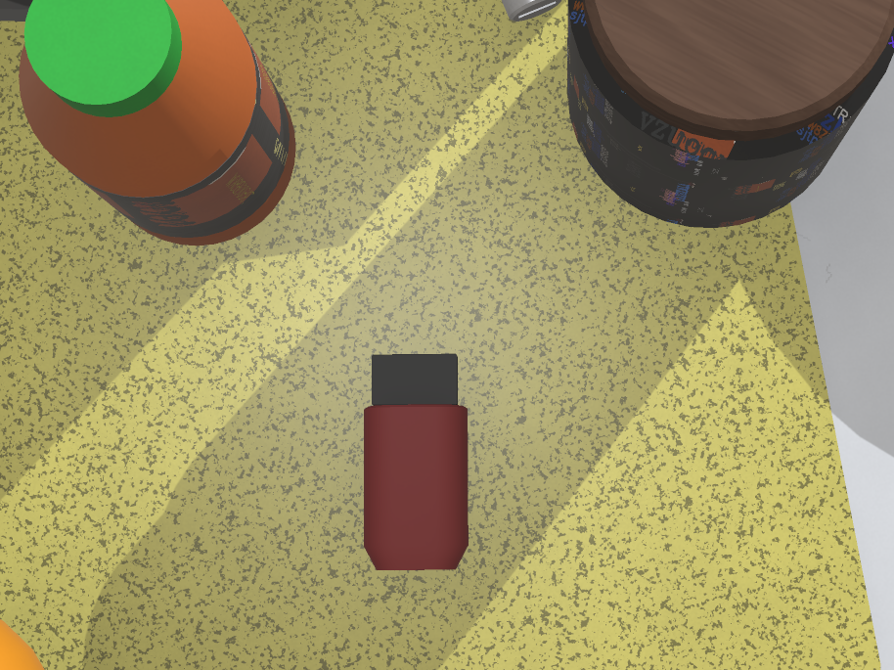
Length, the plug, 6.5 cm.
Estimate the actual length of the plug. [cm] 6.5
